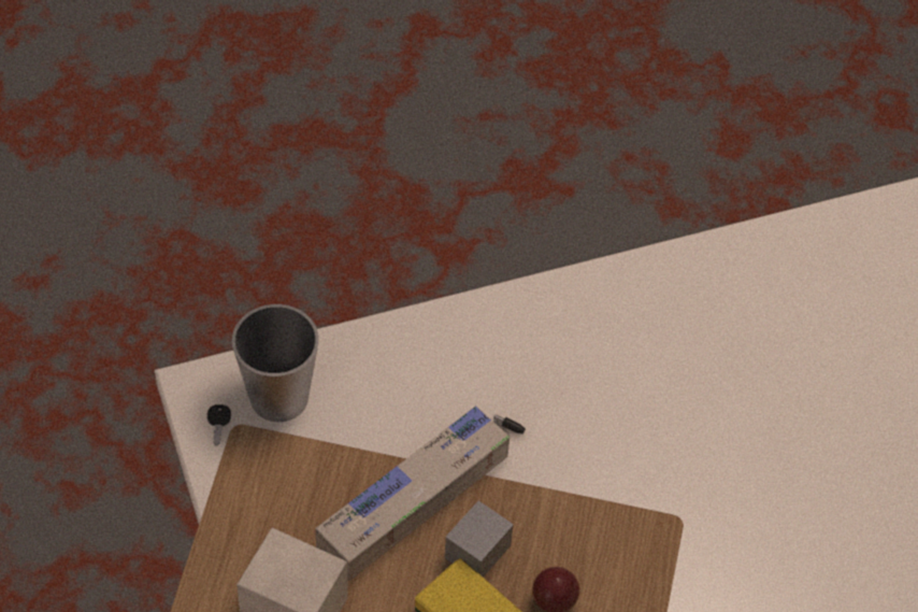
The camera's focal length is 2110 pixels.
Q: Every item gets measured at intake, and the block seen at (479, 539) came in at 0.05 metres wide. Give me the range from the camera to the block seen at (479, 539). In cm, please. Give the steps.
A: Real span = 5.0 cm, as given
Endpoints: (458, 523), (498, 558)
Span in the image = sqrt((498 - 458)^2 + (558 - 523)^2) = 53 px
Distance from the camera = focal length * real span / span in the image = 2110 * 5.0 / 53 = 199.1 cm
